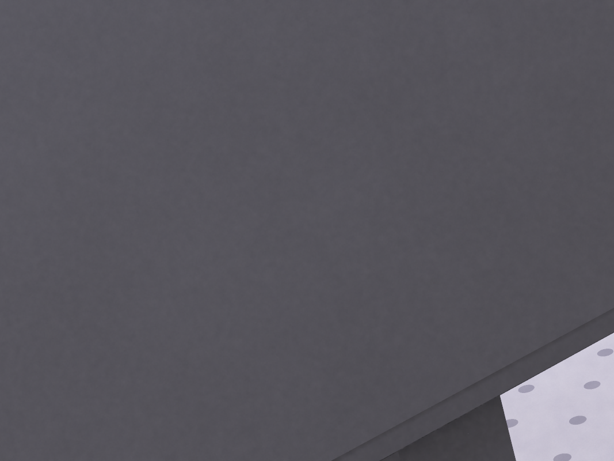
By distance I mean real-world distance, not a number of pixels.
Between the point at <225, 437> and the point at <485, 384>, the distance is 123 millimetres.
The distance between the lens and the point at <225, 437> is 581 millimetres.
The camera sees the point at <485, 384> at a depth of 641 millimetres.
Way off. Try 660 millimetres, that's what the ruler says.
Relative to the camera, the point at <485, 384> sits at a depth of 660 millimetres.
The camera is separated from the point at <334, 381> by 620 millimetres.
